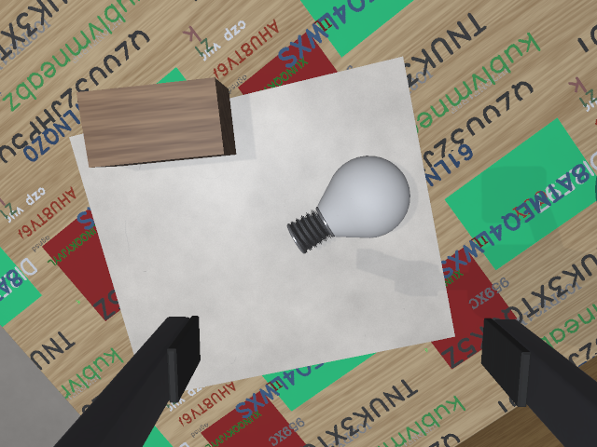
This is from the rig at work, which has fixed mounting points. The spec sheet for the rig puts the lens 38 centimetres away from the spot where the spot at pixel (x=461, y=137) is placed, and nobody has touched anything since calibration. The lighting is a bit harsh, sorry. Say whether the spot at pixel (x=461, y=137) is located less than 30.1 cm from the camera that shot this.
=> No
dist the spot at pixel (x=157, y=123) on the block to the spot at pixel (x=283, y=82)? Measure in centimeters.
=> It comes to 11.6 cm.
